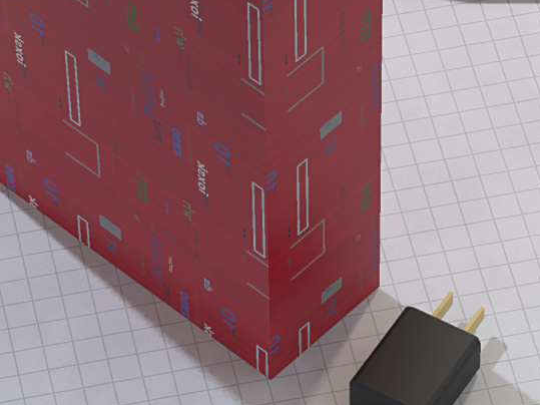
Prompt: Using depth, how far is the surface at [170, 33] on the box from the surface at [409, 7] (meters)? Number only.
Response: 0.23

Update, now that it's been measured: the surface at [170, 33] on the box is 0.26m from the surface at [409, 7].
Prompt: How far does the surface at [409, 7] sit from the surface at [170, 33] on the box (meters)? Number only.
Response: 0.26

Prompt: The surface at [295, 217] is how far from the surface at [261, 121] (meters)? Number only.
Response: 0.07

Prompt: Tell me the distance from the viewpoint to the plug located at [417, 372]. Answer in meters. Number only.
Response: 1.61

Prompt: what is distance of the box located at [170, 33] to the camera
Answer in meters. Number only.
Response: 1.53

